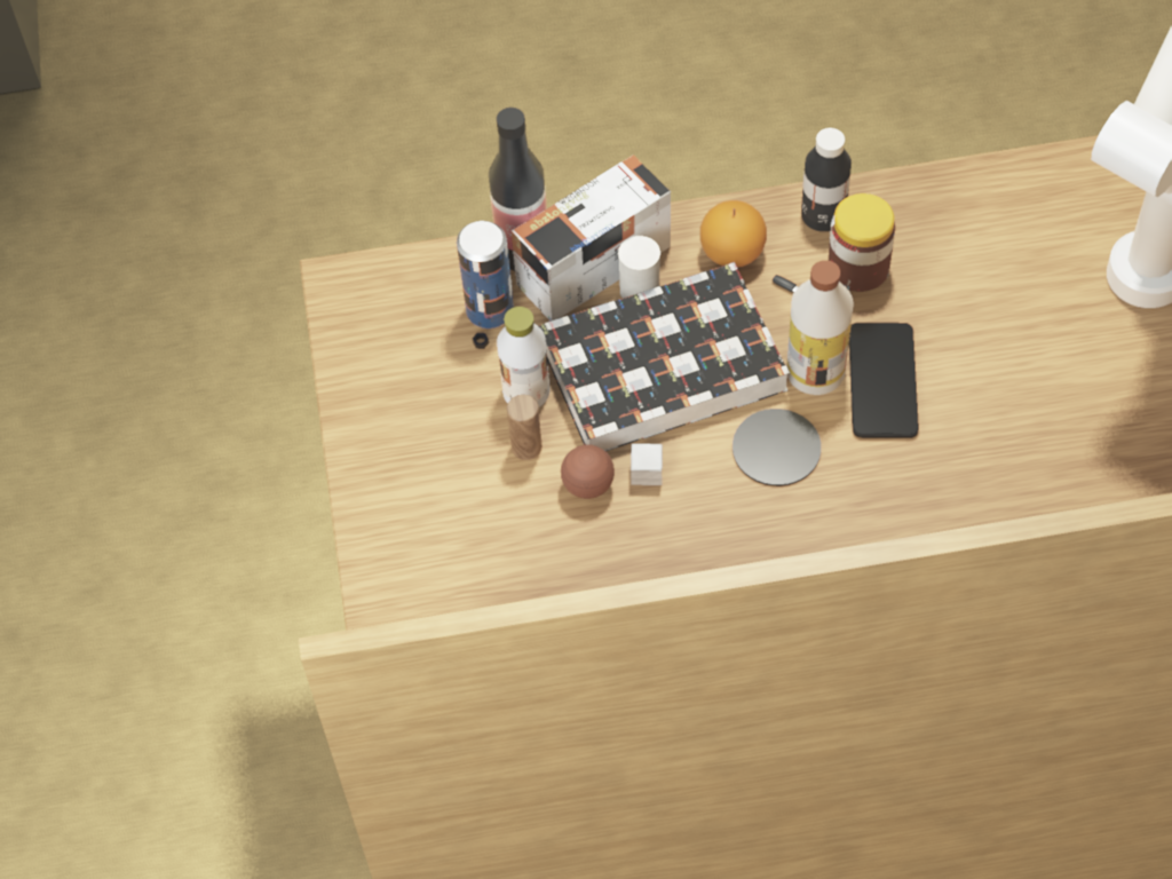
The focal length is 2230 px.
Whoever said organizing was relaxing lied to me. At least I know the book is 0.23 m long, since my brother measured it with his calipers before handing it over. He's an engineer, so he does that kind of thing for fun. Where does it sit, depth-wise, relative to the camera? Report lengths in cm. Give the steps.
True size ≈ 23.0 cm (your figure)
Opposite edges: (561, 391), (764, 324)
Apparent size = √((764 − 561)² + (391 − 324)²) = 214 px
Depth = focal length × true size ÷ apparent size = 2230 × 23.0 ÷ 214 = 239.7 cm
